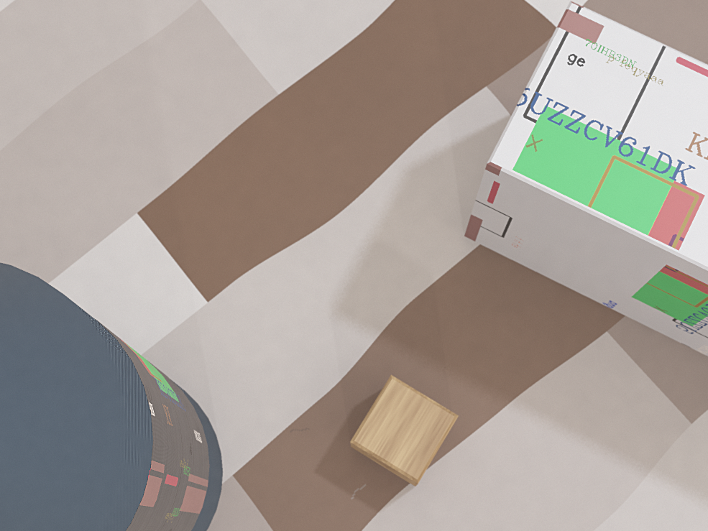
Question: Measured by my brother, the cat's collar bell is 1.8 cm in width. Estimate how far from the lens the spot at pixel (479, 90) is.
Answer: Roughly 48.2 cm.

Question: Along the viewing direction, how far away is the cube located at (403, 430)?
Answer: The camera is 43 cm from the cube located at (403, 430).

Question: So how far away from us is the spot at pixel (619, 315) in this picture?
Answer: It's 46.4 cm away.

